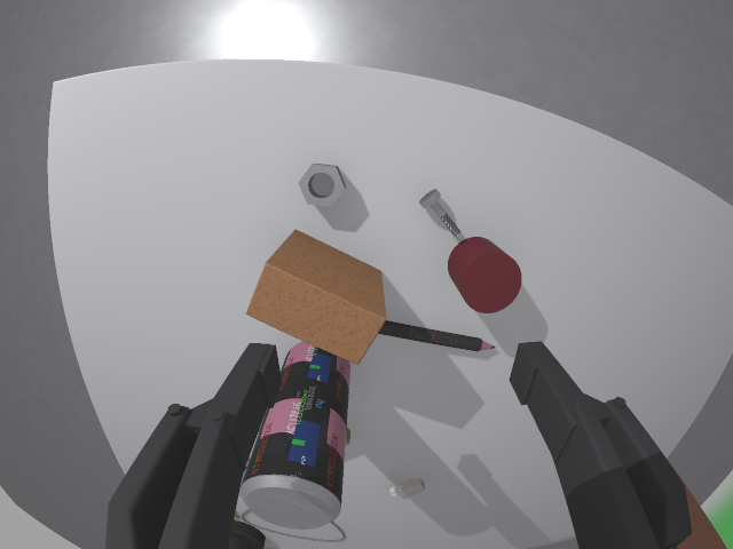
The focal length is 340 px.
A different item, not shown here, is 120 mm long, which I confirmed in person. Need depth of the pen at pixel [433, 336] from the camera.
About 244 mm.
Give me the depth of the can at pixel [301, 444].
About 156 mm.
